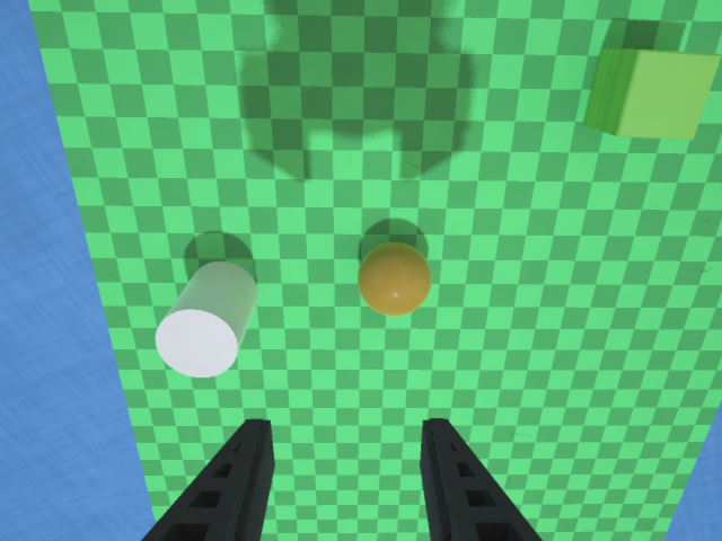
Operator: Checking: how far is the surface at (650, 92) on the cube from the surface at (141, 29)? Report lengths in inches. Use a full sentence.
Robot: As the crow flies, the surface at (650, 92) on the cube to the surface at (141, 29) is 7.8 in.
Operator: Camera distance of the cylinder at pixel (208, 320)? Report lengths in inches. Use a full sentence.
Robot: Along the camera's viewing axis, the cylinder at pixel (208, 320) is 7.8 in out.
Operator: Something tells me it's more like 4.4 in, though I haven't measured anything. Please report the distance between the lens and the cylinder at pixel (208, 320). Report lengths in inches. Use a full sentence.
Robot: Relative to the camera, the cylinder at pixel (208, 320) sits at a depth of 7.8 in.
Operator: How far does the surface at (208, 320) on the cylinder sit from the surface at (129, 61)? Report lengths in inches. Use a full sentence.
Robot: The direct distance between the surface at (208, 320) on the cylinder and the surface at (129, 61) works out to 4.4 in.
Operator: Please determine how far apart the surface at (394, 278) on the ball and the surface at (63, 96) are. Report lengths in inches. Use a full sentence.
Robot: The distance from the surface at (394, 278) on the ball to the surface at (63, 96) is 6.3 in.
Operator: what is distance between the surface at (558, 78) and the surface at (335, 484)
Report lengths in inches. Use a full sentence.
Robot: As the crow flies, the surface at (558, 78) to the surface at (335, 484) is 10.2 in.
